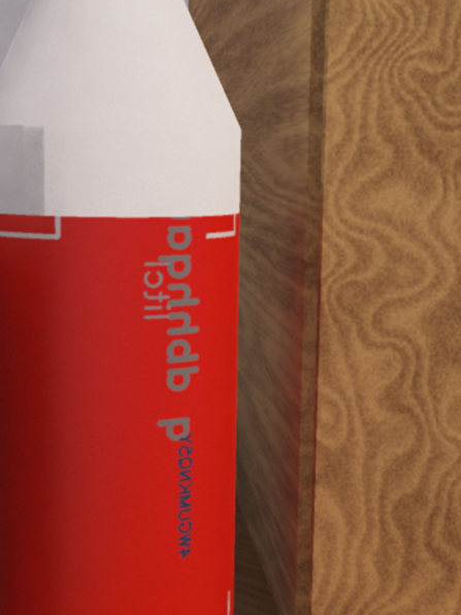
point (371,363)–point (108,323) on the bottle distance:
75 mm
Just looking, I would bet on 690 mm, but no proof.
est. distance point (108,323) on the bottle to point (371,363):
75 mm
